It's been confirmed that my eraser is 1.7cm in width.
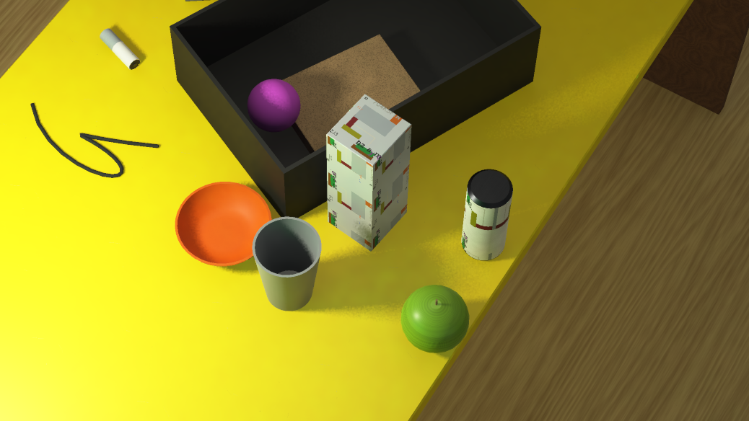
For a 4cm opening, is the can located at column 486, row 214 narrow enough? No
